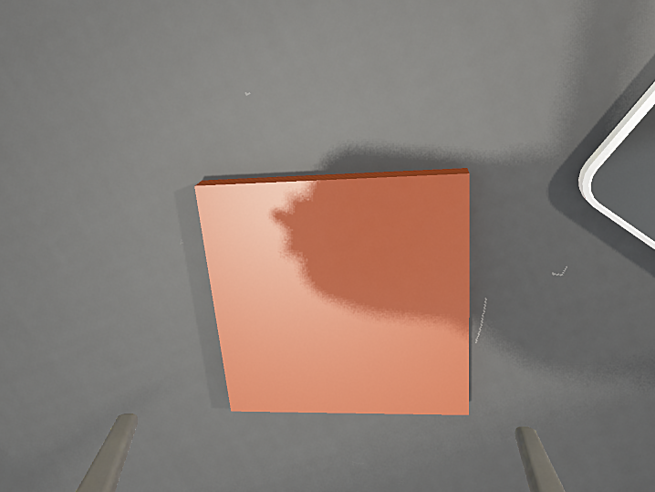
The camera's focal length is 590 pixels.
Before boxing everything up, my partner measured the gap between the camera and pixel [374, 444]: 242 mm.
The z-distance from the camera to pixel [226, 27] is 192 mm.
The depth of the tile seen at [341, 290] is 211 mm.
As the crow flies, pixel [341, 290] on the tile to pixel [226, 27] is 96 mm.
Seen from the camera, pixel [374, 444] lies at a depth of 242 mm.
